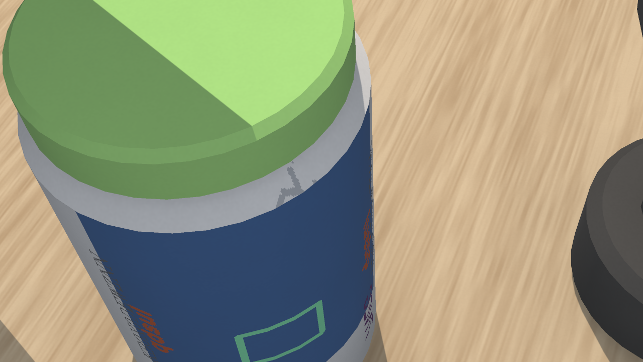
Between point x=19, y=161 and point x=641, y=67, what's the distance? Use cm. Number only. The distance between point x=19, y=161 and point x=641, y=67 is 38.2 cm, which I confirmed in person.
38.2
